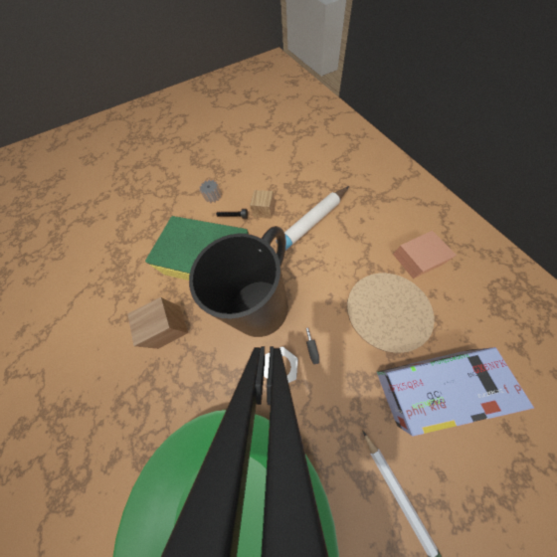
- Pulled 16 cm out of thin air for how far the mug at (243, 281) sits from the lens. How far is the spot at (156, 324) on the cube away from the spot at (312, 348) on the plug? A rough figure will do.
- 16 cm
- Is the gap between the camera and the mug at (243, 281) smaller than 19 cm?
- no
